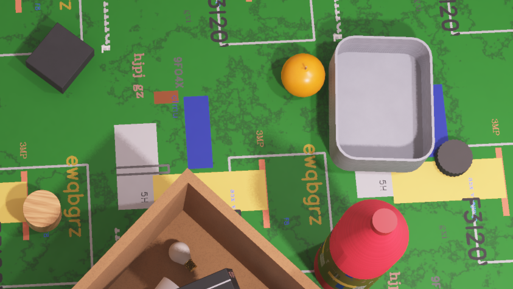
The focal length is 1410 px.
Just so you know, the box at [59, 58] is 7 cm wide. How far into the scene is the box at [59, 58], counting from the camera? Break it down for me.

Physical size = 7.0 cm, as given
Edge pixels: (40, 42), (79, 73)
Size in pixels = sqrt((79 - 40)^2 + (73 - 42)^2) = 50 px
Distance from the camera = focal length * physical size / size in pixels = 1410 * 7.0 / 50 = 197.4 cm
